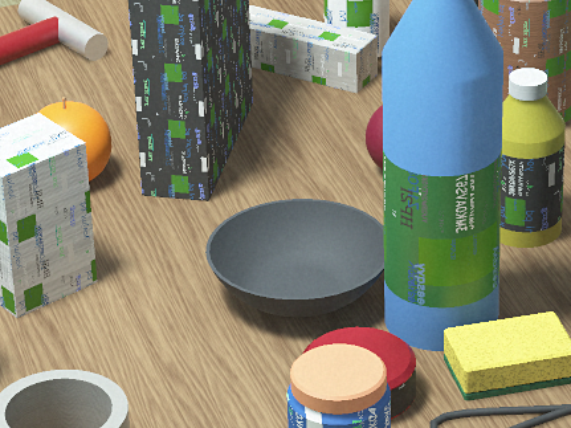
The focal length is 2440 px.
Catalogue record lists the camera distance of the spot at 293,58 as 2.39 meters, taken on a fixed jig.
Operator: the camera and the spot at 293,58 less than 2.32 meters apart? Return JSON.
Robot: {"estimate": false}
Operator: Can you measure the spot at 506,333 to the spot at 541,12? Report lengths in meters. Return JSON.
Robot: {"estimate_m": 0.38}
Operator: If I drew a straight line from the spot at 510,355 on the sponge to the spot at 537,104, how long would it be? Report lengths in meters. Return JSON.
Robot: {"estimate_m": 0.25}
